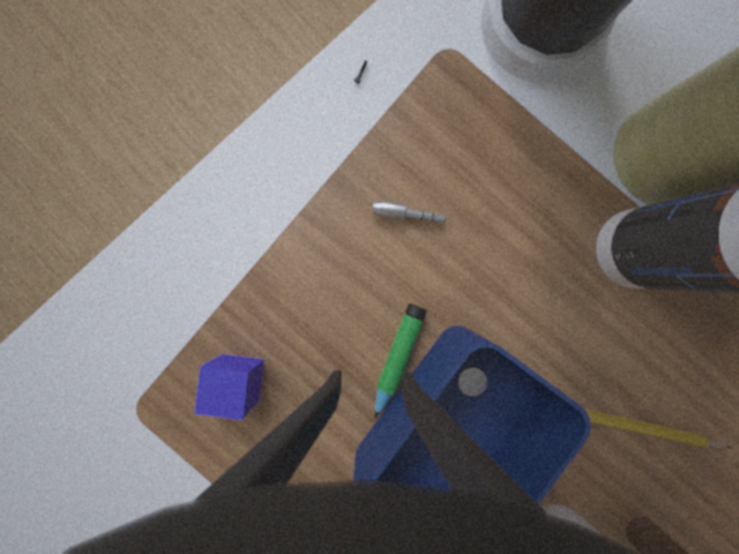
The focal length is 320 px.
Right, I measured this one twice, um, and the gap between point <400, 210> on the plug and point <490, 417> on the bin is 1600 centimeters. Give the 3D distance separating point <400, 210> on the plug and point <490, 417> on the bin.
It looks closer to 16.7 centimeters, so I'd double-check that 1600 centimeters.
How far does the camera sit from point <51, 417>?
24.6 centimeters.
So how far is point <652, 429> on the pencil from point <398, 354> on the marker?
19.3 centimeters.
